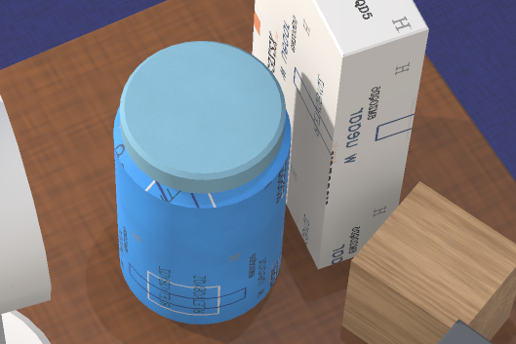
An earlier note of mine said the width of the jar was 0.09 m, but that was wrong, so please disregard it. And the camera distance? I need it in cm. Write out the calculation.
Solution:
Actual size ≈ 7.4 cm
Edge pixels: (116, 182), (287, 182)
Size in pixels = 287 - 116 = 171 px
Focal length ≈ 2110 px
Depth = focal length · actual size / size in pixels = 2110 · 7.4 / 171 = 91.3 cm
